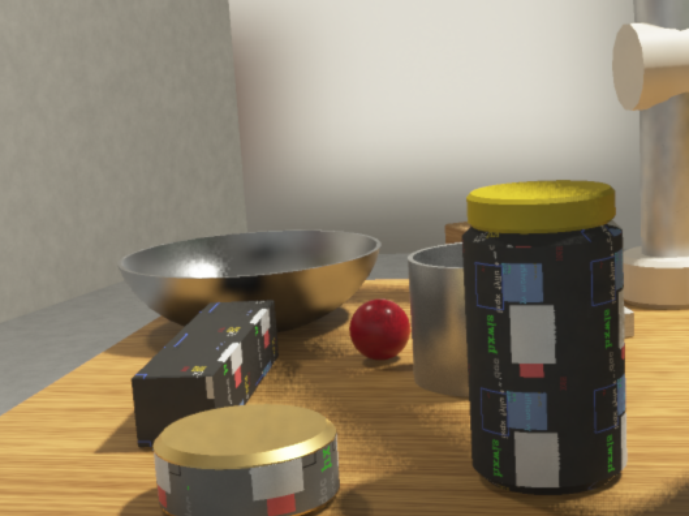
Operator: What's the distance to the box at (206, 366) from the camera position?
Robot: Measured from the camera, the box at (206, 366) is 0.704 m away.
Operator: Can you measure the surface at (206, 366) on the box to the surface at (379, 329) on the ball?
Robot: Taking depth into account, the surface at (206, 366) on the box and the surface at (379, 329) on the ball are 0.158 m apart.
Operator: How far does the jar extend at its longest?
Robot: The span of the jar along its longest direction is 0.141 m.
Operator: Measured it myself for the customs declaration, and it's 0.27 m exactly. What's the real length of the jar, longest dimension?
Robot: The true length of the jar, not its pixel size, is 0.27 m.
